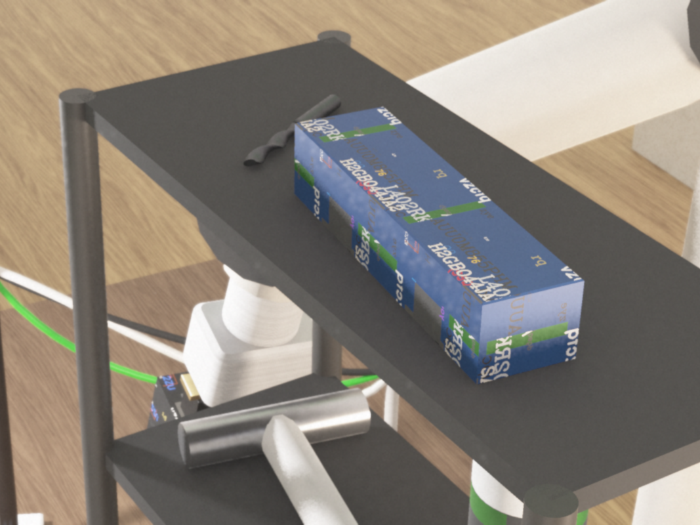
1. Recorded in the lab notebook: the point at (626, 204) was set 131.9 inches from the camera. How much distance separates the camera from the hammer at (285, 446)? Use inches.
approximately 32.1 inches
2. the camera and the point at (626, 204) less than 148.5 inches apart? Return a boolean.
true
